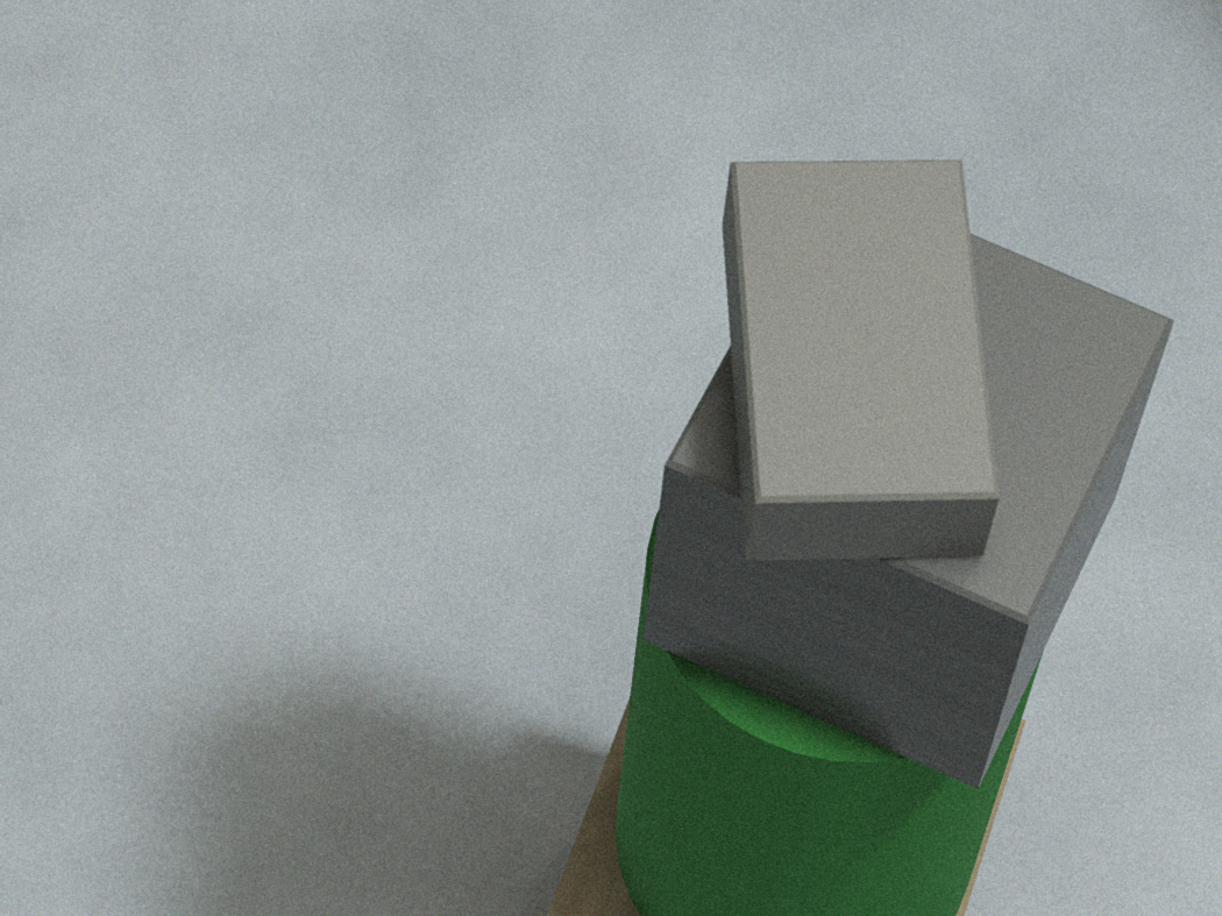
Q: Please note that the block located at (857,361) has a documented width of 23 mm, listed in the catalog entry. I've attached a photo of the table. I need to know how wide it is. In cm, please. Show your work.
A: Actual span = 2.3 cm (as stated)
So the width is 2.3 cm.
